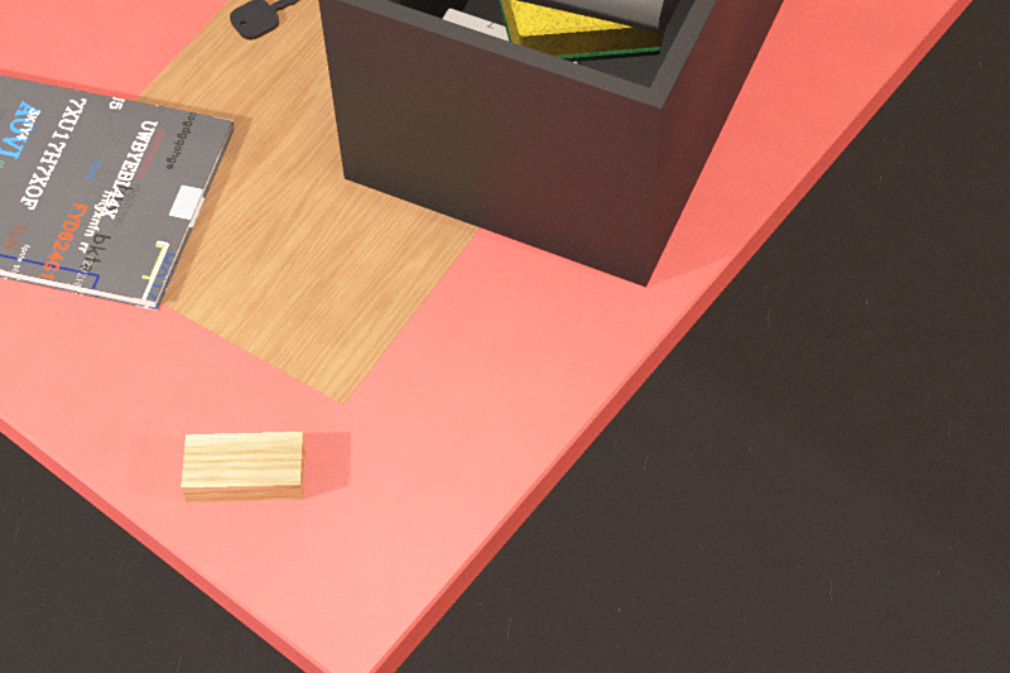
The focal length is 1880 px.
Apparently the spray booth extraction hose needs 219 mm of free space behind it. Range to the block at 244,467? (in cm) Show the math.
Real span ≈ 3.7 cm
Endpoints: (242, 433), (244, 500)
Span in the image = √((244 - 242)² + (500 - 433)²) = 67 px
Depth = focal length · real span / span in the image = 1880 · 3.7 / 67 = 103.8 cm
